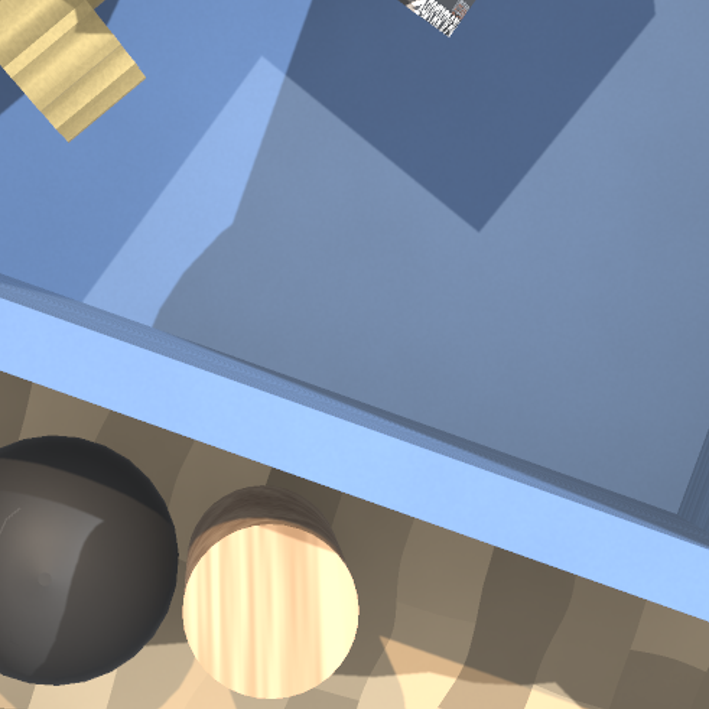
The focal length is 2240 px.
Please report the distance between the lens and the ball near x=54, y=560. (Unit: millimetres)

361 mm.

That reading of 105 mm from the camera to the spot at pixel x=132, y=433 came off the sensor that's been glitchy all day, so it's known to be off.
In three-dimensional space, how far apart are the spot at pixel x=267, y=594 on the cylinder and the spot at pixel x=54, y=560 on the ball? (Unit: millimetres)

37 mm.

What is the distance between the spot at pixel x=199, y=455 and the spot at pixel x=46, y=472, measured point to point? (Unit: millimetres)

43 mm.

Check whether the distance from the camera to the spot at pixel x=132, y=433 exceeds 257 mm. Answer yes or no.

Yes.

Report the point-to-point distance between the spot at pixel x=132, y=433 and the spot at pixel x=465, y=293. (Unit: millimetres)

65 mm.

